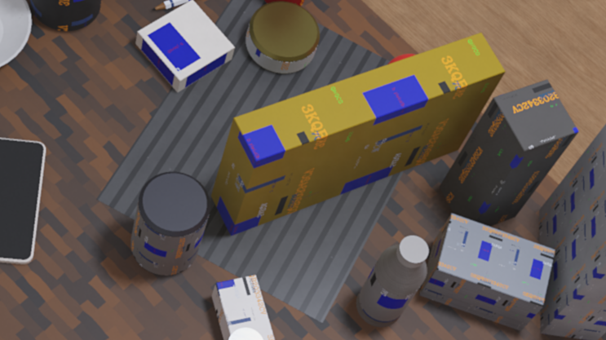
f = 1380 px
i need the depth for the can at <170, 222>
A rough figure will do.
1.4m.
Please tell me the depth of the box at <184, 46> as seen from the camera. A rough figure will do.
1.6m.
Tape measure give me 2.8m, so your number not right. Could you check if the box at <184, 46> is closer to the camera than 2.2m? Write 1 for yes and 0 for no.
0
